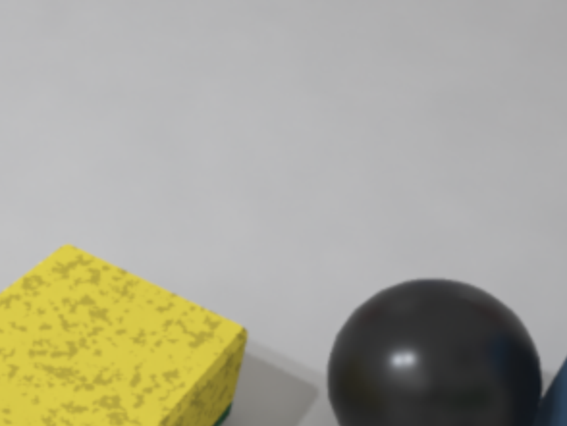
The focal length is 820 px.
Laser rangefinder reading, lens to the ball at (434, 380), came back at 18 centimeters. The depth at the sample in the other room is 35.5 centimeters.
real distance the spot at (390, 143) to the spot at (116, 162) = 11.5 centimeters
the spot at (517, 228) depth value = 31.7 centimeters
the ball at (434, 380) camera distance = 18 centimeters
